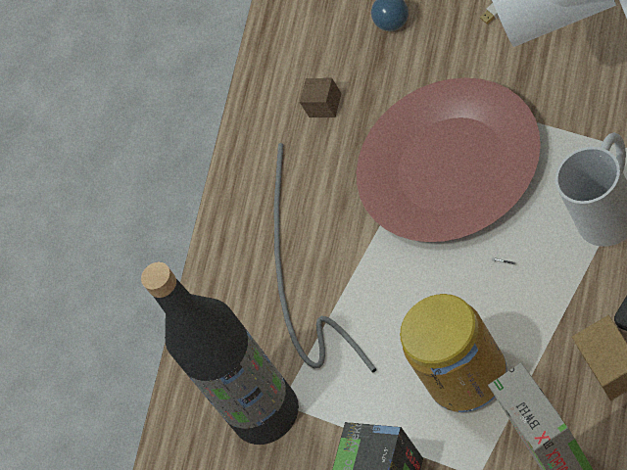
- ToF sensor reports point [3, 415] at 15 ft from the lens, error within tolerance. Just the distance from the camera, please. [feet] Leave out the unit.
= 15
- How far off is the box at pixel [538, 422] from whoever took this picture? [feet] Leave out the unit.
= 9
